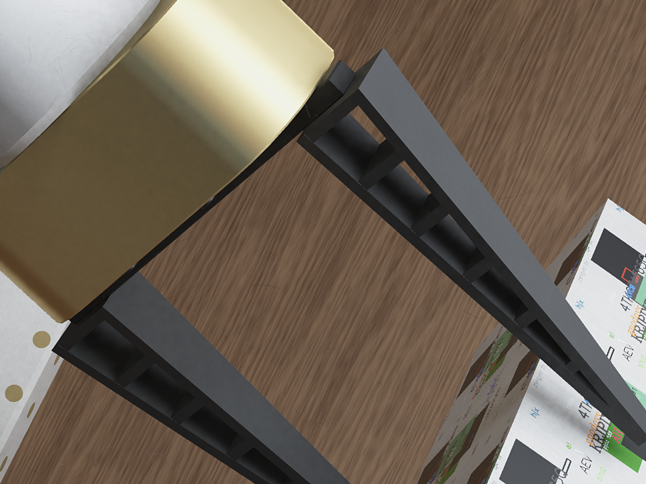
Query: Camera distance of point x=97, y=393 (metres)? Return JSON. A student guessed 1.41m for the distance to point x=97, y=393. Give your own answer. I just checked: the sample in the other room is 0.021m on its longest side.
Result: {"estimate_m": 1.793}
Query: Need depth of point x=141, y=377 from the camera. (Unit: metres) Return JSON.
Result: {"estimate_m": 0.724}
